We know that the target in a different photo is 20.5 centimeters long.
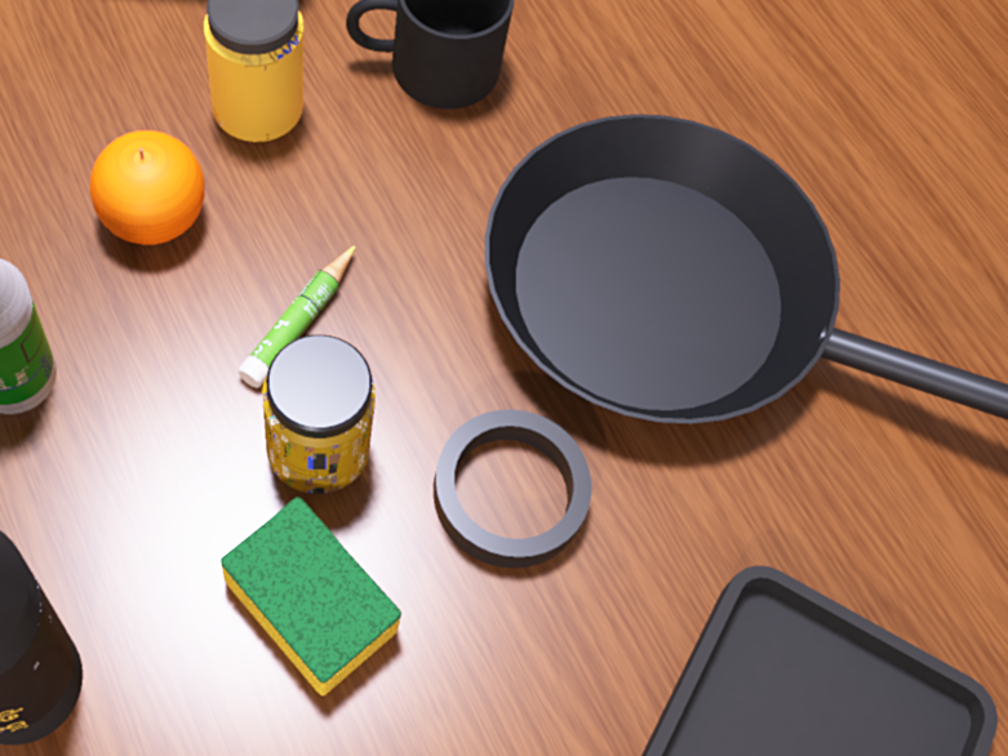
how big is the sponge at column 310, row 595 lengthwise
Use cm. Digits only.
10.1
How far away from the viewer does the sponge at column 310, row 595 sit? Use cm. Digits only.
80.9
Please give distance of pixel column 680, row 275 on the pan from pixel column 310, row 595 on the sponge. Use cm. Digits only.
35.5
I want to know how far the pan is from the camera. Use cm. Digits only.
95.9
